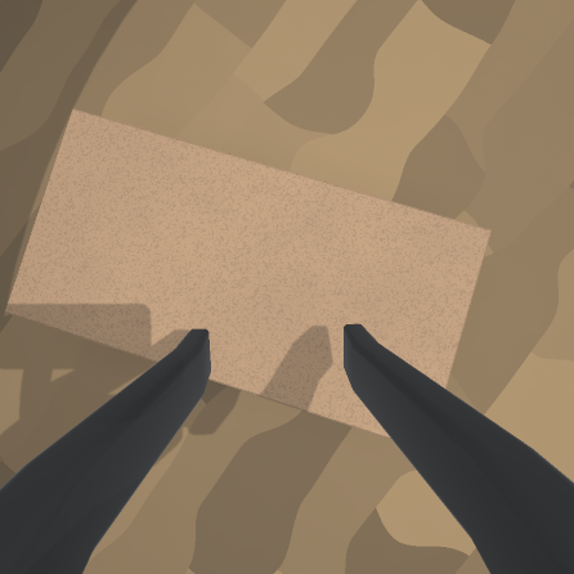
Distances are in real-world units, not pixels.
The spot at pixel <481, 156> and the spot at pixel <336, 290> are 14.5 cm apart.
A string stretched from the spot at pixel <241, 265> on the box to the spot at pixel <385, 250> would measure 6.1 cm.
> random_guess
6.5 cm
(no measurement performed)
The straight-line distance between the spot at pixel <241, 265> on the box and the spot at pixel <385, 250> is 6.1 cm.
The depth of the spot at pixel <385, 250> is 17.7 cm.
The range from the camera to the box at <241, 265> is 17.9 cm.
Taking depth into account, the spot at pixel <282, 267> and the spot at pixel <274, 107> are 12.8 cm apart.
